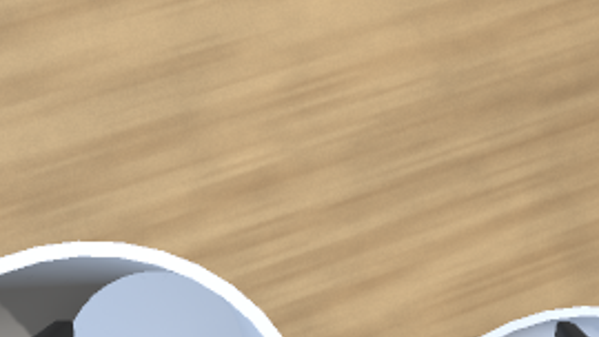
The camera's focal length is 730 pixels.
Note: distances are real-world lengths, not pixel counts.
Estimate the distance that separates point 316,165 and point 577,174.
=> About 9.6 centimetres, straight-line.
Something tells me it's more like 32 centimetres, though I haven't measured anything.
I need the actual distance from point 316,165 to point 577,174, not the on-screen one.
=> Around 9.6 centimetres, point to point.
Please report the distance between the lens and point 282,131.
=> Point 282,131 sits about 25.5 centimetres away.
